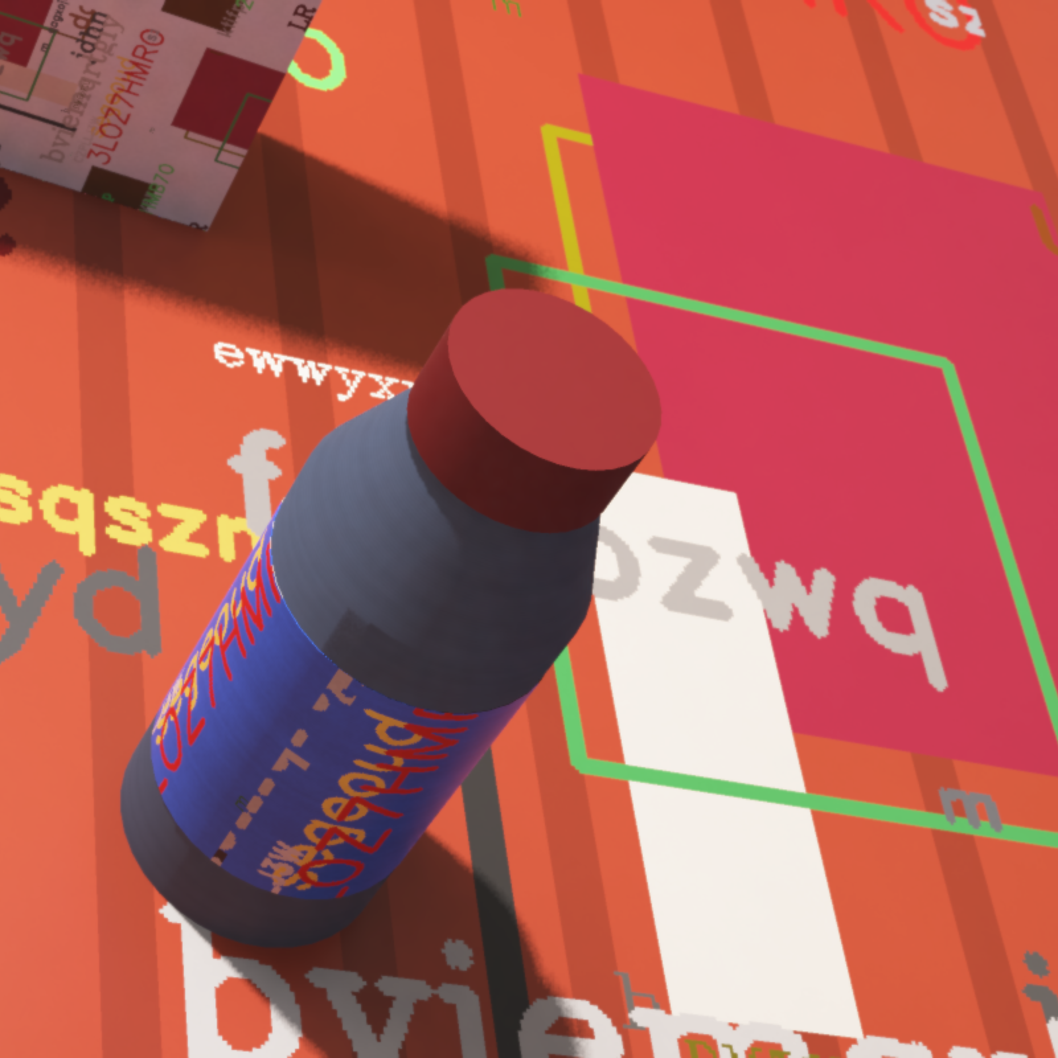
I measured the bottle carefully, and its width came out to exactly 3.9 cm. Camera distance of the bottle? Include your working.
Physical span ≈ 3.9 cm (from the question)
Edge pixels: (269, 524), (516, 710)
Apparent span = √((516 − 269)² + (710 − 524)²) = 309 px
Focal length ≈ 2600 px
Depth = focal length × physical span / apparent span = 2600 × 3.9 / 309 = 32.8 cm
